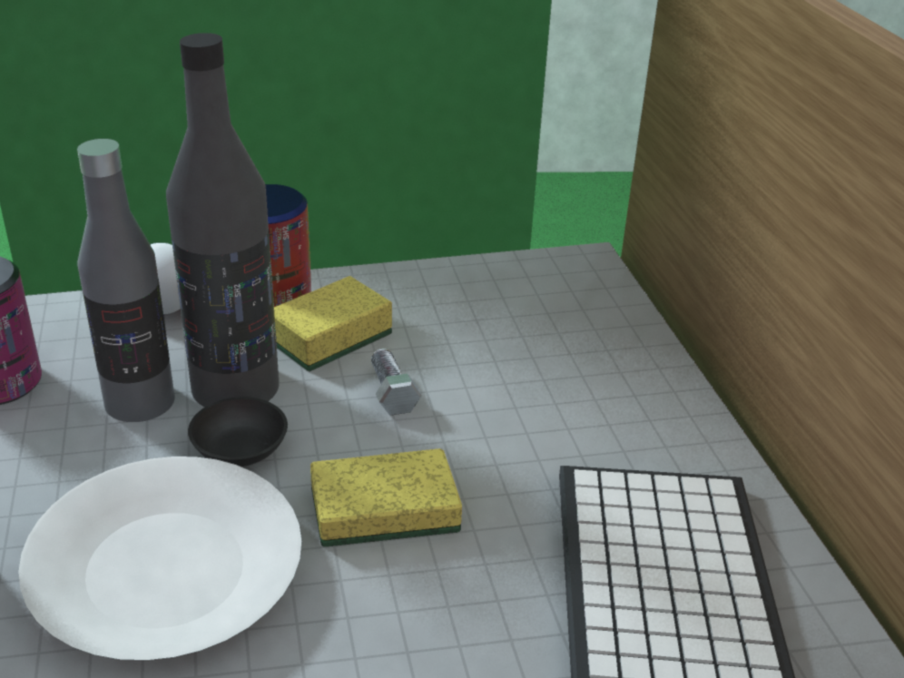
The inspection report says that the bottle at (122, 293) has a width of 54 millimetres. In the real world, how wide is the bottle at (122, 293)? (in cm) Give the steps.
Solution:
Real size = 5.4 cm (your figure)
There's nothing to calculate: the width is 5.4 cm.
